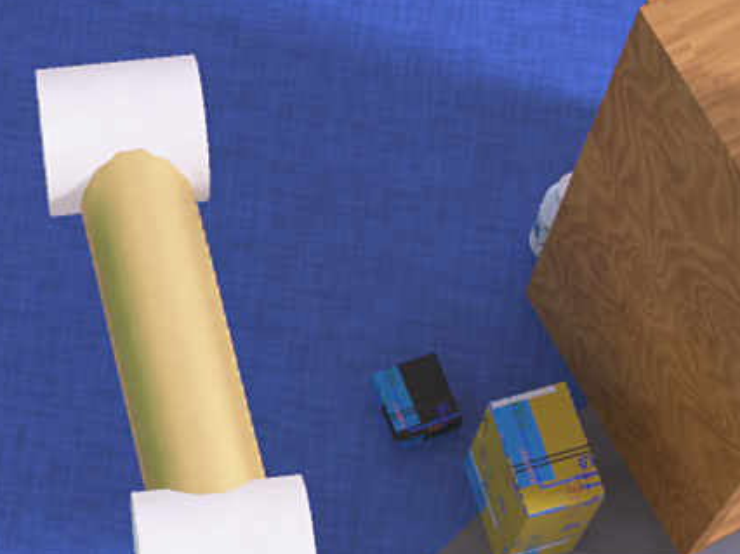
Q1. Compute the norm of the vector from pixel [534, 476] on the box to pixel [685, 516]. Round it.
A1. 17 cm

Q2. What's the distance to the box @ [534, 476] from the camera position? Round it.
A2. 218 cm

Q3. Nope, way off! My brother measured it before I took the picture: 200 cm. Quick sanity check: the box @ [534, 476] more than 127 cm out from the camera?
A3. yes

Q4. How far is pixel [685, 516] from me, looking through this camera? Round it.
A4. 210 cm

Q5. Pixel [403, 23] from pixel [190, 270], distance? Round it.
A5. 53 cm

